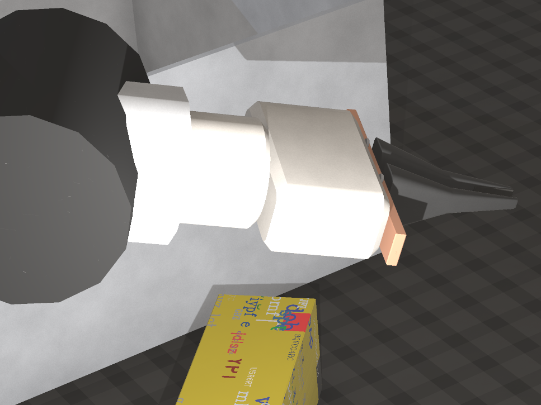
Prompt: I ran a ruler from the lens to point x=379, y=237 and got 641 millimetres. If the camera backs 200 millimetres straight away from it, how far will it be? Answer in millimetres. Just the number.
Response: 841

